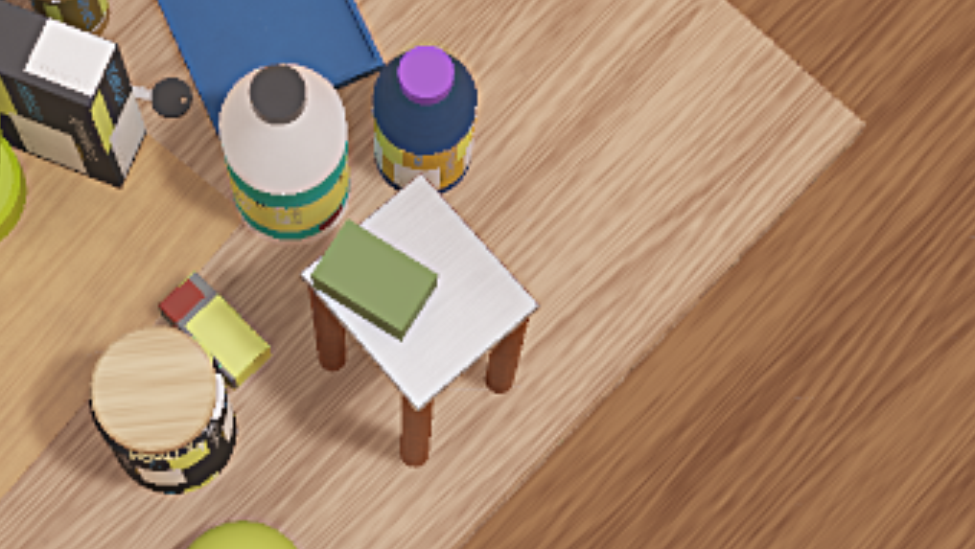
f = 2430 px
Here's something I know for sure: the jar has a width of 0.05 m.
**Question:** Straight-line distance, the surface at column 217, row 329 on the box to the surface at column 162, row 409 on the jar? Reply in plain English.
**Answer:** 0.1 m

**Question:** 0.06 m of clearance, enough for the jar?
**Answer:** yes

